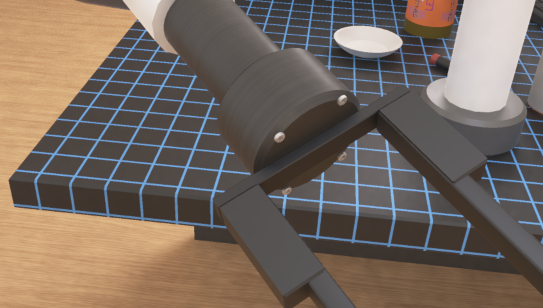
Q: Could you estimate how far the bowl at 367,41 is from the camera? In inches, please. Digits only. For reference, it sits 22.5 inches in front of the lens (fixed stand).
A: 22.5
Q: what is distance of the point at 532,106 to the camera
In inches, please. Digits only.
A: 18.7
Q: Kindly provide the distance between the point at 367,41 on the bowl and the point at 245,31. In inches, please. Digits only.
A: 13.6
